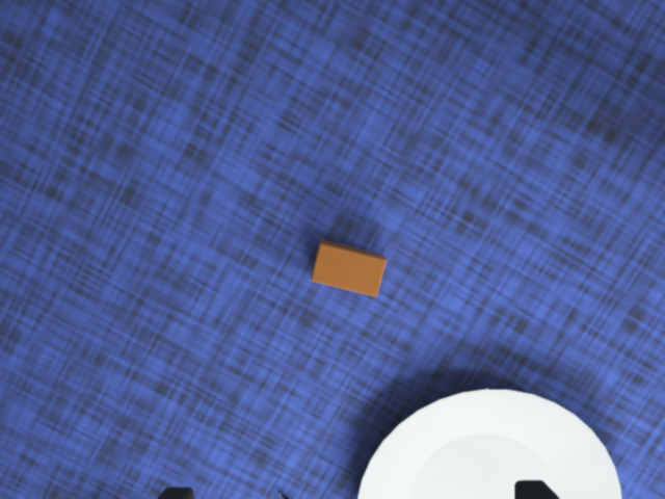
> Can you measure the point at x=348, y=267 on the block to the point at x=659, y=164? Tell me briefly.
Approximately 27.1 cm.
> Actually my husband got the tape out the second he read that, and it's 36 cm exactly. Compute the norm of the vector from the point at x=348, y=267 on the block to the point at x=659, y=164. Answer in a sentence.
I get 36 cm.
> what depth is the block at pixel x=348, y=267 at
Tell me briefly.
Depth: 47.3 cm.
